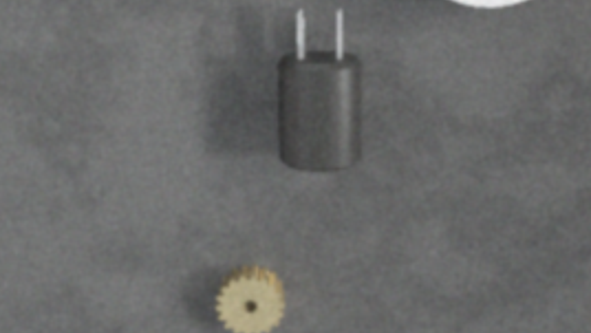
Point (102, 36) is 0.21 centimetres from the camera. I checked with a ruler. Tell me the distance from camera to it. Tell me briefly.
I think there's been a mix-up: it looks like 28.9 centimetres, not 0.21 centimetres.
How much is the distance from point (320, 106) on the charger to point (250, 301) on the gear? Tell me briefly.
9 centimetres
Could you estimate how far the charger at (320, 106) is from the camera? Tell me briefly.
About 27.2 centimetres from the camera.
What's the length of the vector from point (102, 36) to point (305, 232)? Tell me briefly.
It comes to 10.2 centimetres.
